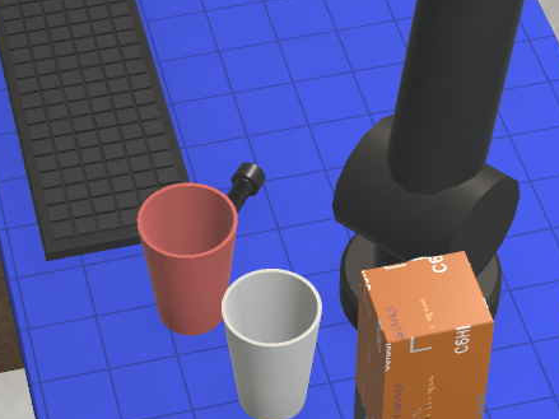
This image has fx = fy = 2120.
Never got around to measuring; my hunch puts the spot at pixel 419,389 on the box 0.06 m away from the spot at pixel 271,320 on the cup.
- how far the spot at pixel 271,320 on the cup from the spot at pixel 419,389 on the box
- Roughly 0.2 m
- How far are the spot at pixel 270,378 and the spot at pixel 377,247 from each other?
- Roughly 0.15 m
